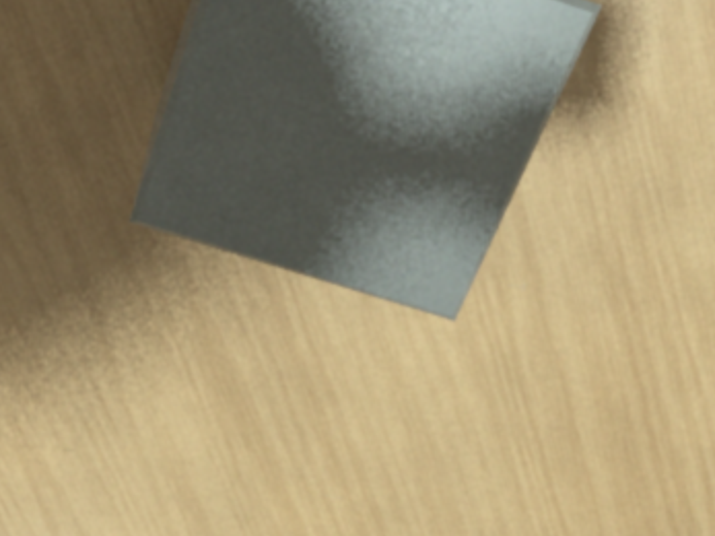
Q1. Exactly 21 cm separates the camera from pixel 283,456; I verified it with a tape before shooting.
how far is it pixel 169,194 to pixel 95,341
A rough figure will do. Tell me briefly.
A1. 6 cm

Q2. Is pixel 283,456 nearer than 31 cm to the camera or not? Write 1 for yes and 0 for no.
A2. 1

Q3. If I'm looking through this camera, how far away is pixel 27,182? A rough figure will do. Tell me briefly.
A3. 18 cm.

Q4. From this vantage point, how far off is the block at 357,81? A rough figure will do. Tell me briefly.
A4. Depth: 14 cm.

